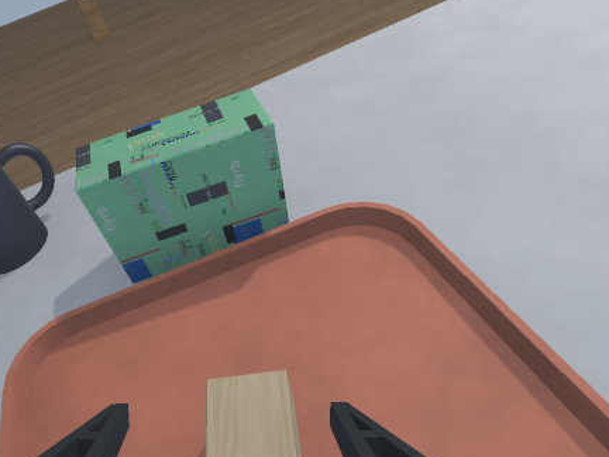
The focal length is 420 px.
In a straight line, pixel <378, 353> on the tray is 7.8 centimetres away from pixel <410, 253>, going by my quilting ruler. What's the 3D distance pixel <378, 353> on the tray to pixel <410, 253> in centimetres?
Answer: 7.8 centimetres
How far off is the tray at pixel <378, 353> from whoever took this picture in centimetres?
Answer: 24 centimetres
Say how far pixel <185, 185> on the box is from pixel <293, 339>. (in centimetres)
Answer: 11.6 centimetres
